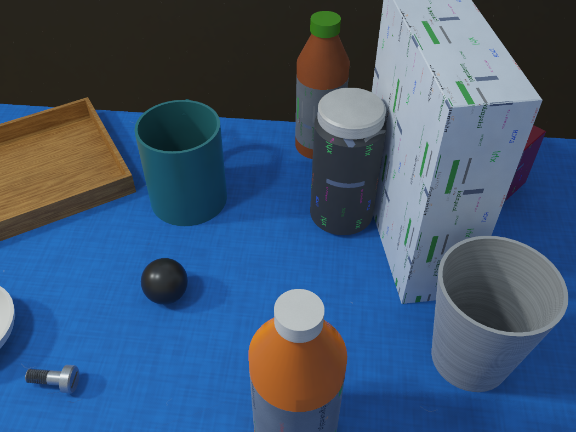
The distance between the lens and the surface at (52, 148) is 71 cm.
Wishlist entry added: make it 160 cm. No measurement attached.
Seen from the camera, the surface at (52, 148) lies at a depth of 71 cm.
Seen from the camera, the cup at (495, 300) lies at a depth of 52 cm.
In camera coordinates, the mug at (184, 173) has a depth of 58 cm.
